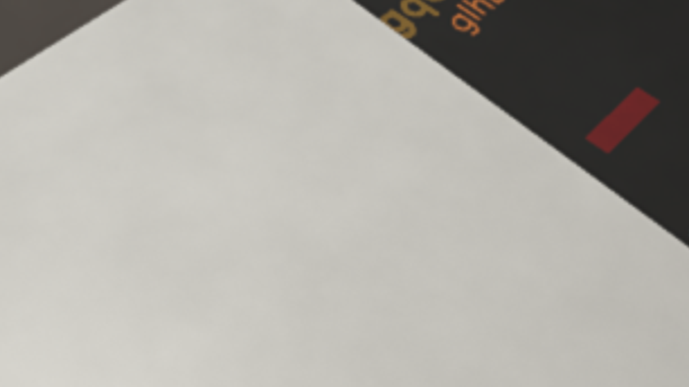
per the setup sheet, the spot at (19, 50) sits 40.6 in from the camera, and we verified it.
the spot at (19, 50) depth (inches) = 40.6
